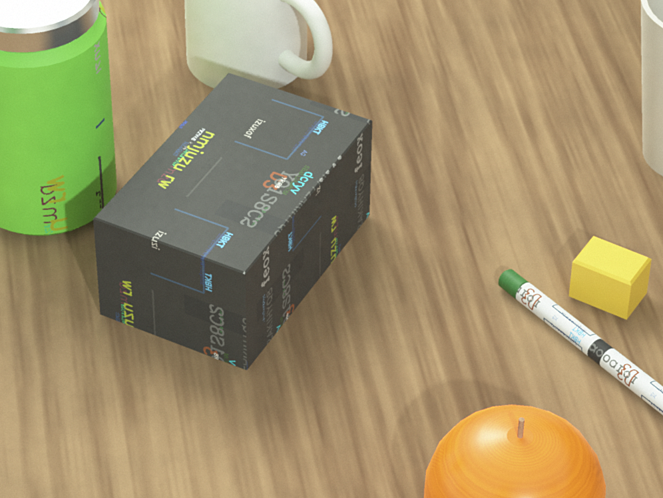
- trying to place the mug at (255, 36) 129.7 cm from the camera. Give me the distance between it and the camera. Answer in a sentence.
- The mug at (255, 36) sits 125.4 cm from the camera.
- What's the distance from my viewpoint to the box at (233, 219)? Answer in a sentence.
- The depth of the box at (233, 219) is 110.2 cm.
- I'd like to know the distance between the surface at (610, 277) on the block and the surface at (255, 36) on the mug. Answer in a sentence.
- The Euclidean distance from the surface at (610, 277) on the block to the surface at (255, 36) on the mug measures 25 cm.
